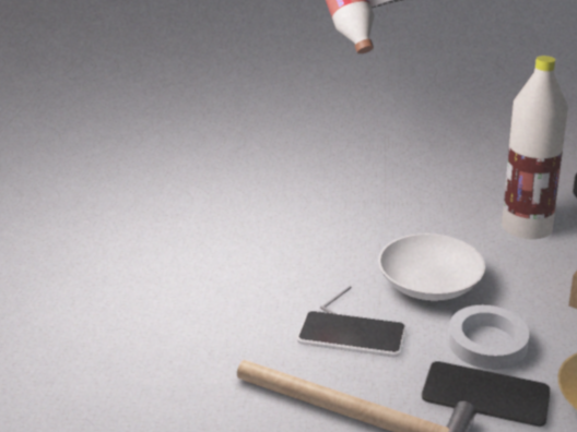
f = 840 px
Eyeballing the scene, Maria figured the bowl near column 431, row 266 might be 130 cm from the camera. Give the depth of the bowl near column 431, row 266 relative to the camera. roughly 134.3 cm
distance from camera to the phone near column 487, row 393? roughly 107.4 cm
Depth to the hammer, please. roughly 101.9 cm
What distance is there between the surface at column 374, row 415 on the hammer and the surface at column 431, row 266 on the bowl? roughly 36.1 cm
